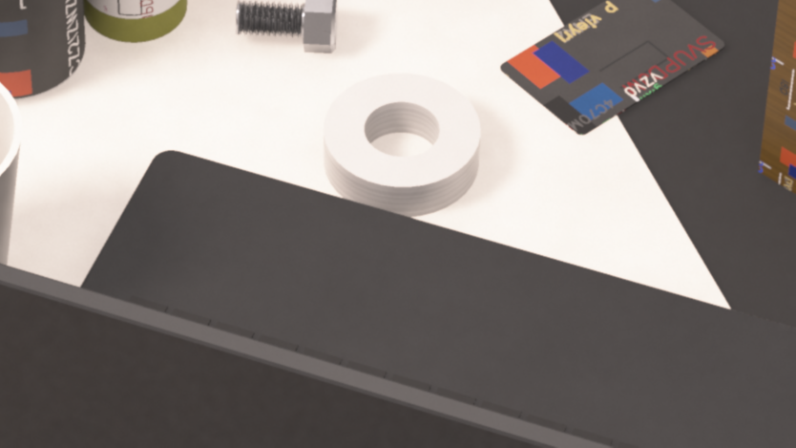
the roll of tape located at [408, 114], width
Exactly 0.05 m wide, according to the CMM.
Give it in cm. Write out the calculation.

Actual size = 5.0 cm (given)
No estimate is needed, so the answer is 5.0 cm.
